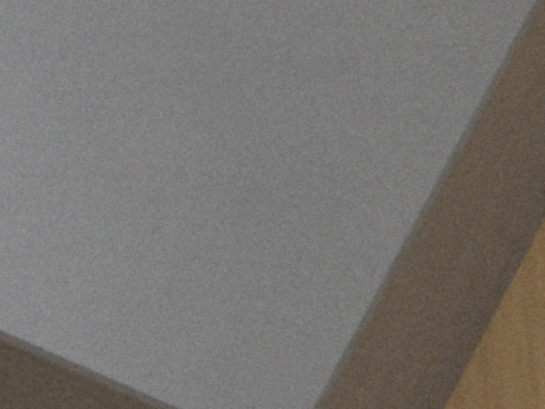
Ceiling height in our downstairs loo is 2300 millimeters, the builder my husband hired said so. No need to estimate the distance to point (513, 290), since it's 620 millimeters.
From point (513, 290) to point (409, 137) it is 80 millimeters.
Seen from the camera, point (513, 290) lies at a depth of 620 millimeters.
